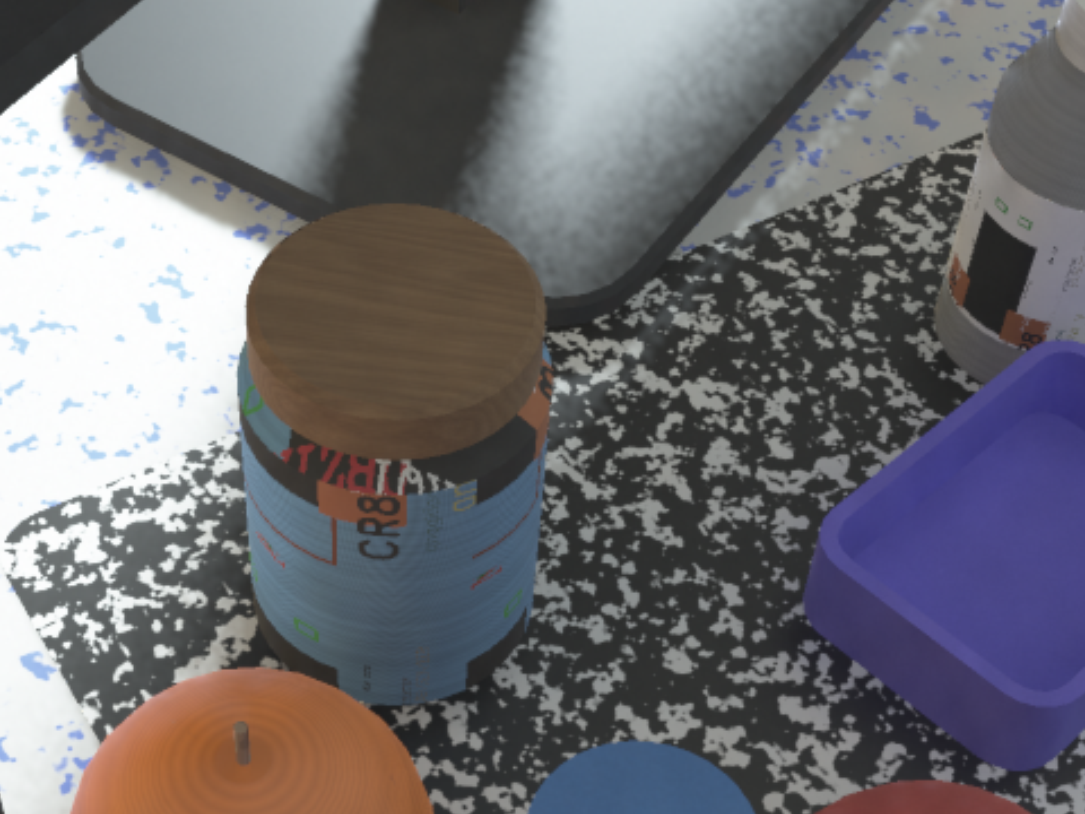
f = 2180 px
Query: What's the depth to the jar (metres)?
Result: 0.394m
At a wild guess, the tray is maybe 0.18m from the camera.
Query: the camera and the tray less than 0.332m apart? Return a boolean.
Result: false
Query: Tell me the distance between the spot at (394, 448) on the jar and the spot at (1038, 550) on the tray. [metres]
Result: 0.171m
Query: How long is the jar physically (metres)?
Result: 0.104m
